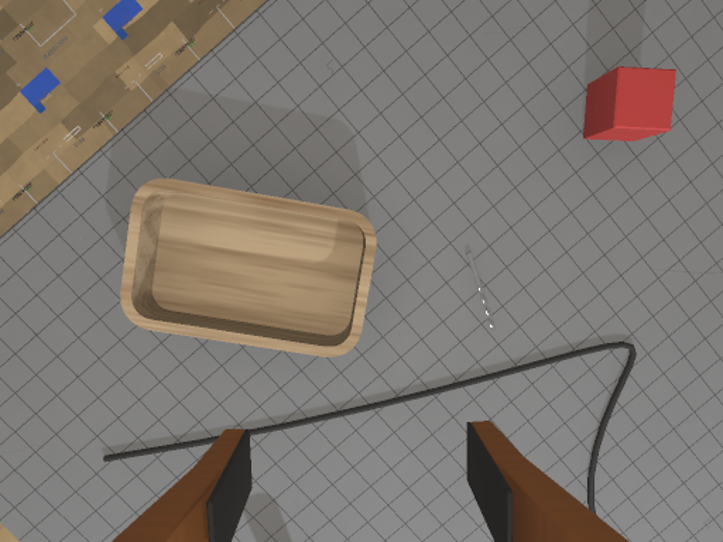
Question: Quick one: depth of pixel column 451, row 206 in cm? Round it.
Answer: Looks like 26cm.

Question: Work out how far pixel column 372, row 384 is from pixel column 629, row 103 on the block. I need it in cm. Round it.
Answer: Roughly 20cm.

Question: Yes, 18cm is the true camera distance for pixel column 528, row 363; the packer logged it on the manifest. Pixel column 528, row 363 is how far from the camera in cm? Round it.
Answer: 18cm.

